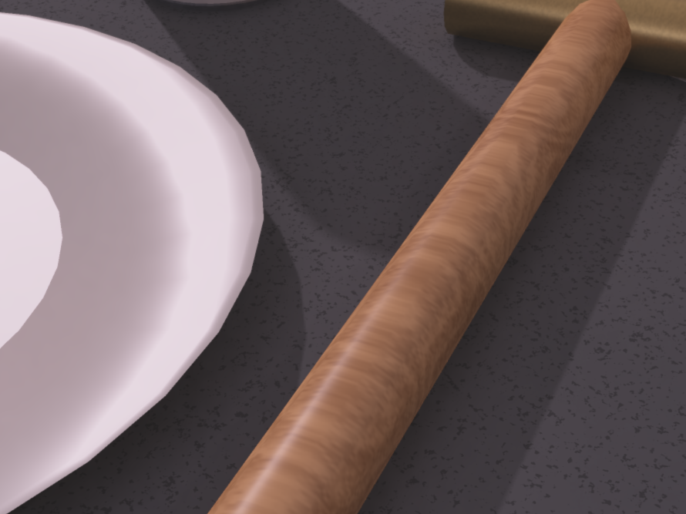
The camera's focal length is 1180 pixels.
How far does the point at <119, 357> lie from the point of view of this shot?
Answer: Around 274 millimeters
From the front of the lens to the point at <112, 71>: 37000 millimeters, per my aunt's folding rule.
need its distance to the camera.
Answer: That 37000 millimeters doesn't fit this picture. I'd estimate 384 millimeters.
